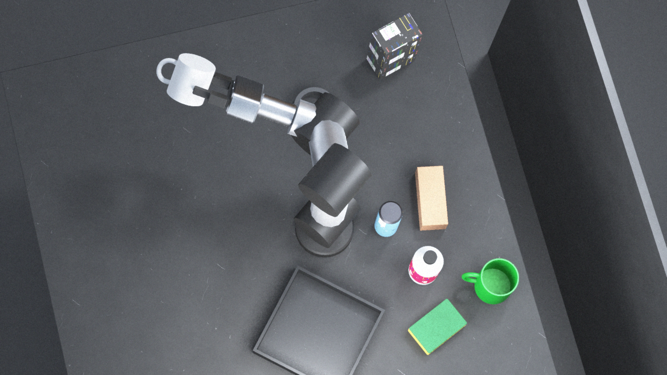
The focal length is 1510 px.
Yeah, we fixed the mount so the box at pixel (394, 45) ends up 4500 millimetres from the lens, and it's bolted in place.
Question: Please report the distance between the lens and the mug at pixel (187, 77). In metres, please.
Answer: That's 4.12 m.

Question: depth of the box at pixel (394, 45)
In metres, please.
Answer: That's given as 4.5 m.

